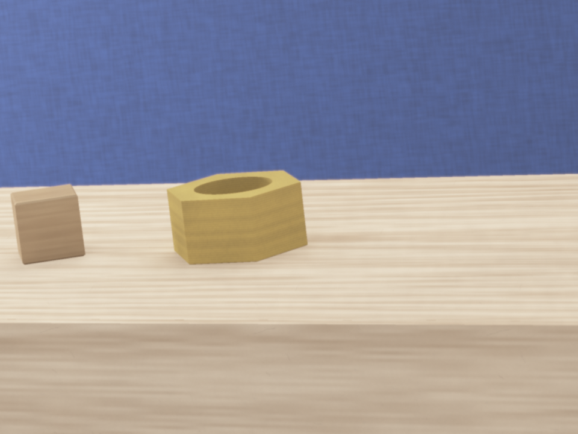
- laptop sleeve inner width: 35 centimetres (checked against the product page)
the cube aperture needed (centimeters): 2.1
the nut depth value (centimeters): 75.4
